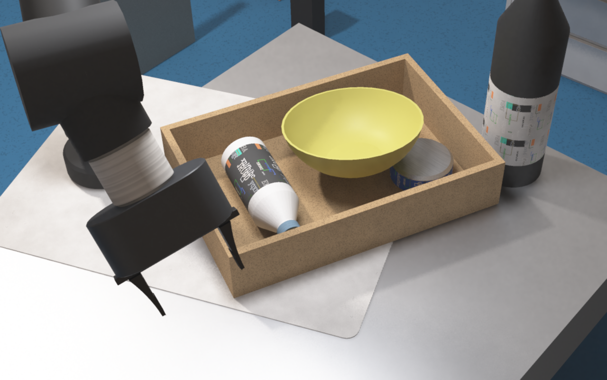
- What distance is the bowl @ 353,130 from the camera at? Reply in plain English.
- That's 1346 millimetres.
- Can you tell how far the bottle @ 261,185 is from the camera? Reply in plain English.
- Estimated at 1219 millimetres.
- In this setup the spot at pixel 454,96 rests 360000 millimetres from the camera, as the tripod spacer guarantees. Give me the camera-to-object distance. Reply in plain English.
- About 2717 millimetres, going by the photo. Is 360000 millimetres a typo?
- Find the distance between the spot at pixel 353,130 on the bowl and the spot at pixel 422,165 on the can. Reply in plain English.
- Around 122 millimetres.
